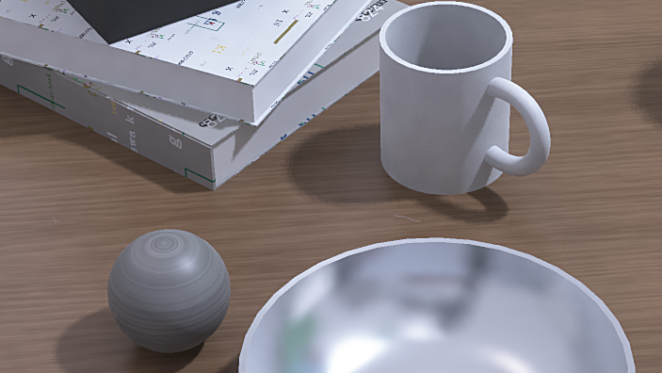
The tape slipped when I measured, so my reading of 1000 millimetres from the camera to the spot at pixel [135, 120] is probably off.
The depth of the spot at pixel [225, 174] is 946 millimetres.
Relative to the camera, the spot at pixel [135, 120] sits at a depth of 954 millimetres.
